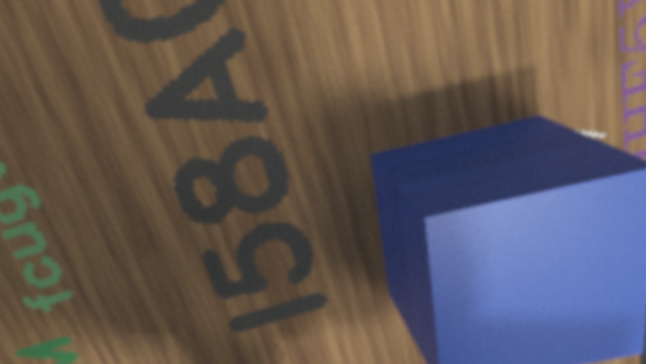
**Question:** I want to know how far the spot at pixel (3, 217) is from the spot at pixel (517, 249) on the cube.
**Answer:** 9.8 cm.

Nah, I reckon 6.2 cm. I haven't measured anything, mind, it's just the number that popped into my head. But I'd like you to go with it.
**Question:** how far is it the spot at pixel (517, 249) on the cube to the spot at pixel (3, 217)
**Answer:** 9.8 cm.

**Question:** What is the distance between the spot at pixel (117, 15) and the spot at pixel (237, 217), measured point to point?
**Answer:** 4.6 cm.

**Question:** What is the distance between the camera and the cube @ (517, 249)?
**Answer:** 9.4 cm.

